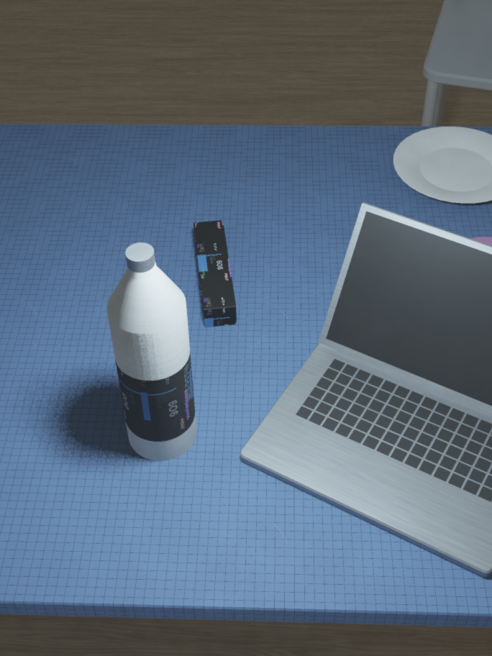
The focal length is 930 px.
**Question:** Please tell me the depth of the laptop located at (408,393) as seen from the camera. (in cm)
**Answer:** 122.5 cm

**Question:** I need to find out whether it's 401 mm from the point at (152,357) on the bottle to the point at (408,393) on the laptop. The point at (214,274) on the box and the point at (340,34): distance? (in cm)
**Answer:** 216 cm

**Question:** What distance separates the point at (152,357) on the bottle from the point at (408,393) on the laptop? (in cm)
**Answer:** 37.4 cm

